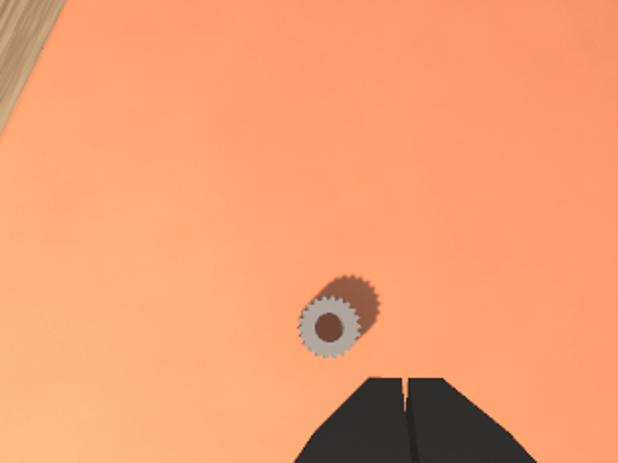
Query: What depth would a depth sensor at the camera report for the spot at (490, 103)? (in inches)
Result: 14.7 in
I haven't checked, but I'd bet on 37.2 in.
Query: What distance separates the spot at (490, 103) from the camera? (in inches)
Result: 14.7 in
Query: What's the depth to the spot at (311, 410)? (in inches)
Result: 14.1 in
